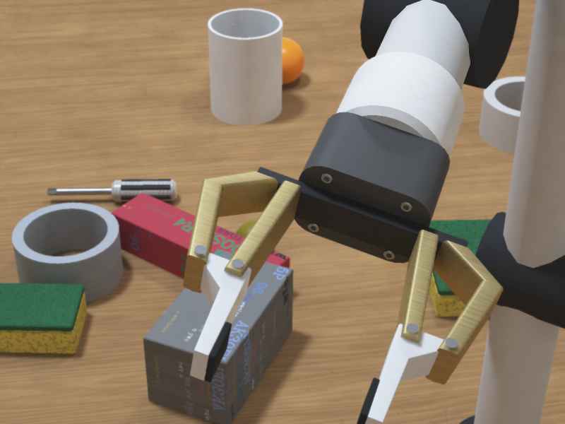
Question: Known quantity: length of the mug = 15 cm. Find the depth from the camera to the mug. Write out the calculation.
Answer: Physical size ≈ 15.0 cm (your figure)
Edges: (245, 8), (245, 125)
Size in the image = 125 − 8 = 117 px
Focal length ≈ 1040 px
Distance from the camera = focal length × physical size ÷ size in the image = 1040 × 15.0 ÷ 117 = 133.3 cm
